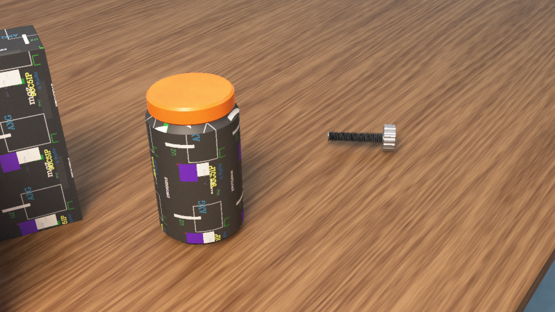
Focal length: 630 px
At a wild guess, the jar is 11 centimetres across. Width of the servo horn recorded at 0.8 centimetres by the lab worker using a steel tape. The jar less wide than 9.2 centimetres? yes
